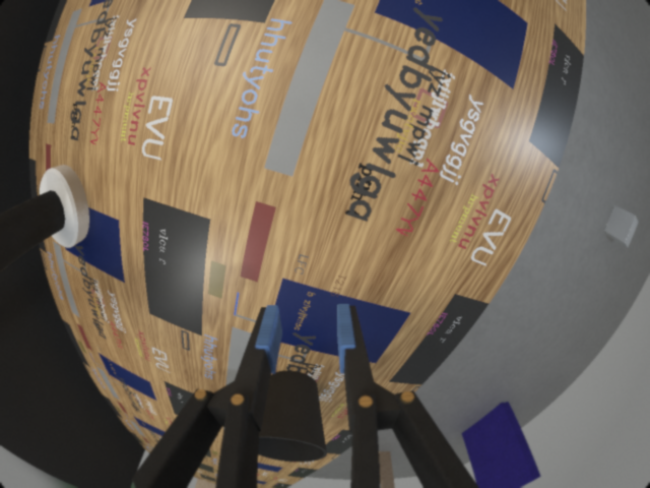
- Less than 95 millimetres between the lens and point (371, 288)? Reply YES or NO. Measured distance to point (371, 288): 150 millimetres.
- NO
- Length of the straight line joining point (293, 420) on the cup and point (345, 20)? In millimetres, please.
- 235 millimetres
